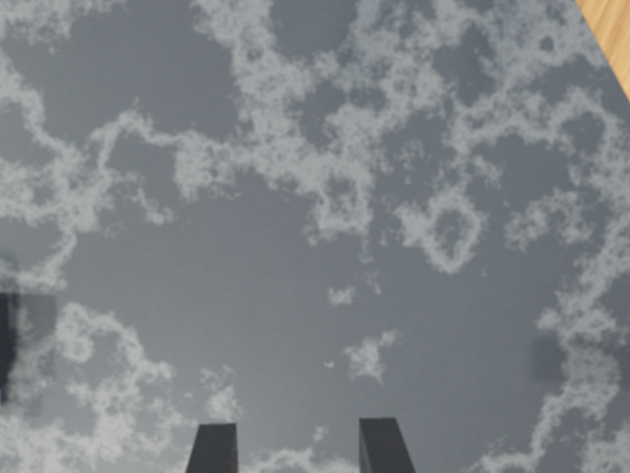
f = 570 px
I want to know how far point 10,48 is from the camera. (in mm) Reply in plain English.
The distance from the camera to point 10,48 is 203 millimetres.

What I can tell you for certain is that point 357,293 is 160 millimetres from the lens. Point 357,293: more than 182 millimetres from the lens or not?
No.

